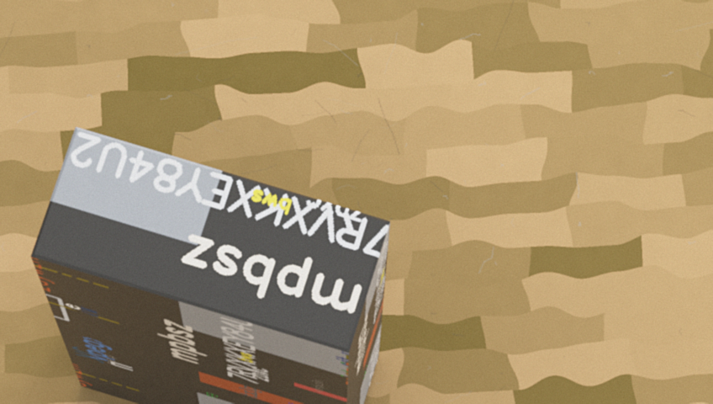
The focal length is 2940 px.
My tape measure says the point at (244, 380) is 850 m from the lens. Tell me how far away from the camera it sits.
That 850 m doesn't fit this picture. I'd estimate 849 millimetres.
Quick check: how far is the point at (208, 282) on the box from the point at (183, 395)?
132 millimetres
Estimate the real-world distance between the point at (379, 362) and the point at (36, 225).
120 millimetres
